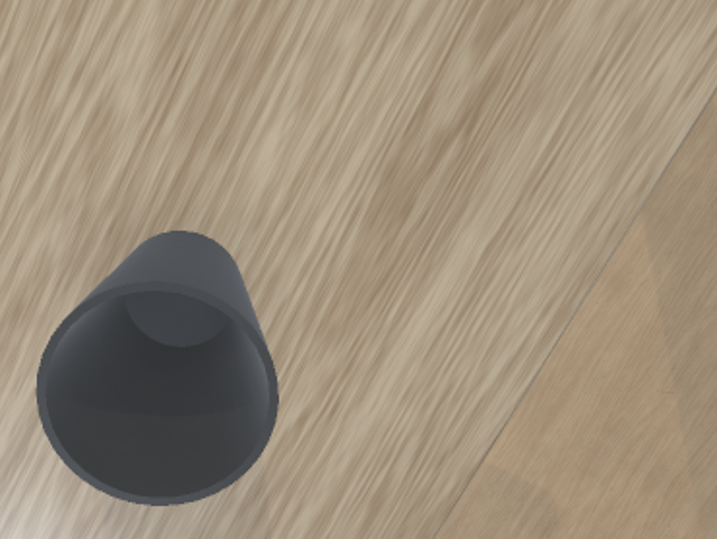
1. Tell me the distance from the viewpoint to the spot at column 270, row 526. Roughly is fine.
The depth is 43cm.
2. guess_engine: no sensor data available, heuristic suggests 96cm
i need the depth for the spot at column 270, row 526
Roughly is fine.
Roughly 43cm from the viewpoint.
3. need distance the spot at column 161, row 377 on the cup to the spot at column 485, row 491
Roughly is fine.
About 88cm, straight-line.
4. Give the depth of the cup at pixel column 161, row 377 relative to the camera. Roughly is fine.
37cm.
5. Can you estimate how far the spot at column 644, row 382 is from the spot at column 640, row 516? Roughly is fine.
I get 18cm.
